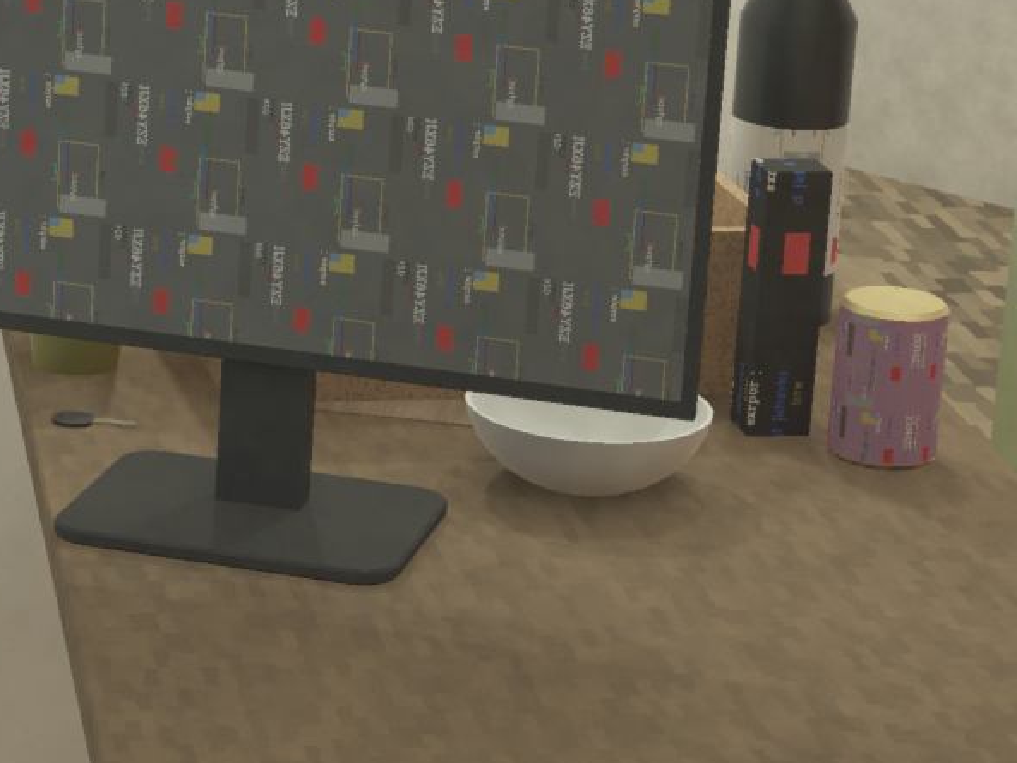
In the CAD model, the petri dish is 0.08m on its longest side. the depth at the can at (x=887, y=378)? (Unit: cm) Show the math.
Actual span ≈ 12.5 cm
Edges: (880, 469), (896, 286)
Span in the image = sqrt((896 - 880)^2 + (469 - 286)^2) = 184 px
Focal length ≈ 3880 px
Distance = focal length * actual span / span in the image = 3880 * 12.5 / 184 = 263.6 cm
